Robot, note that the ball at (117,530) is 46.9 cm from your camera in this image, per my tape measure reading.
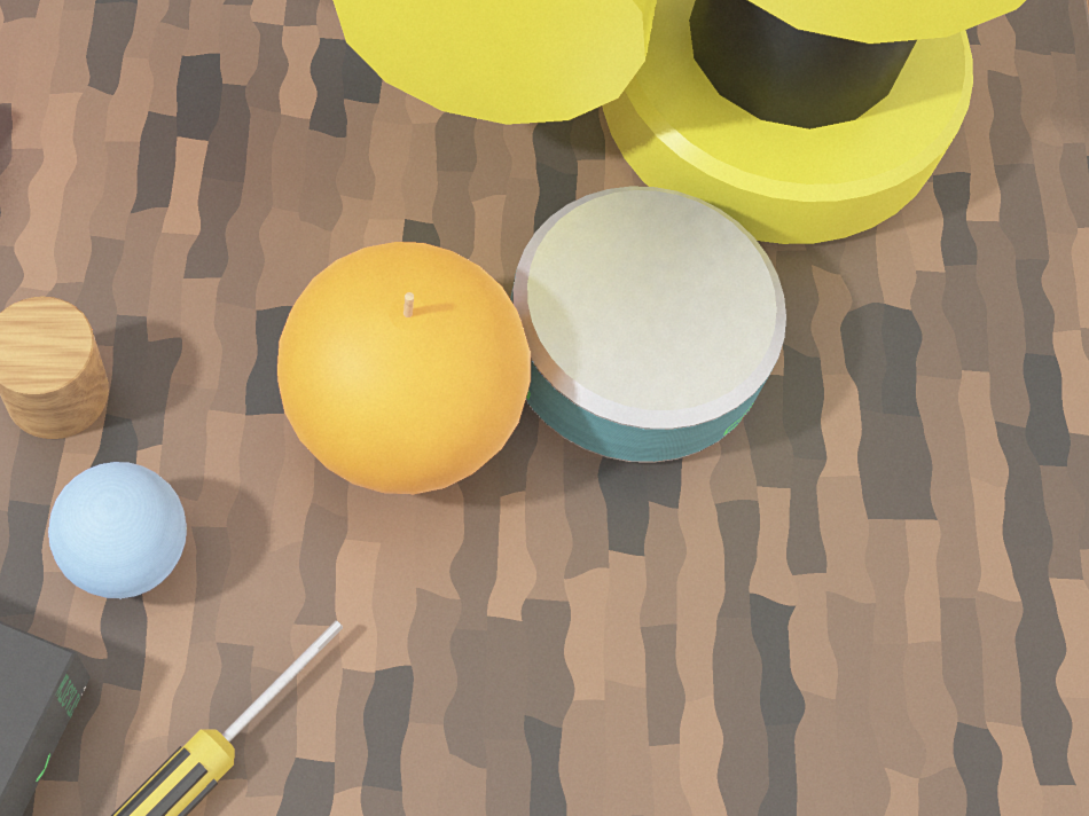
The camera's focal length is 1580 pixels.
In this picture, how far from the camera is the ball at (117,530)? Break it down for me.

Depth ~ 46.9 cm, as given
There's nothing to calculate: the depth is 46.9 cm.
